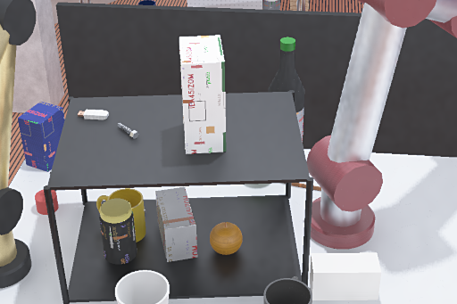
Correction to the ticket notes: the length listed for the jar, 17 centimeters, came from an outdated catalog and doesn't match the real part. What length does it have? ~12 centimeters
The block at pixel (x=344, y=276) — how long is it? ~12 centimeters
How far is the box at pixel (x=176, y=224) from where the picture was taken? ~141 centimeters
